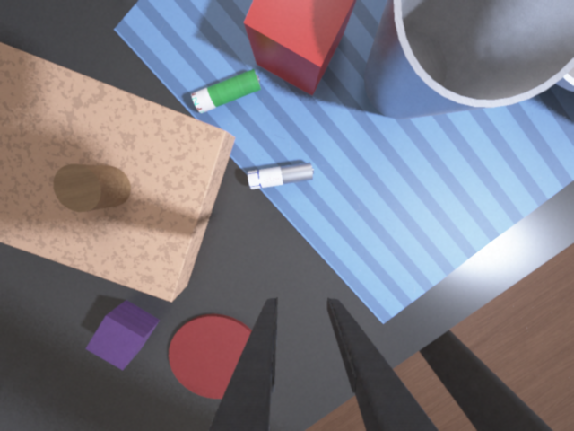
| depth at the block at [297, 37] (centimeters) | 13 |
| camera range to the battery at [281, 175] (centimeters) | 17.8 |
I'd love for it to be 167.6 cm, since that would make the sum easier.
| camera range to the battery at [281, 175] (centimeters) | 17.8 |
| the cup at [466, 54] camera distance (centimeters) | 15.6 |
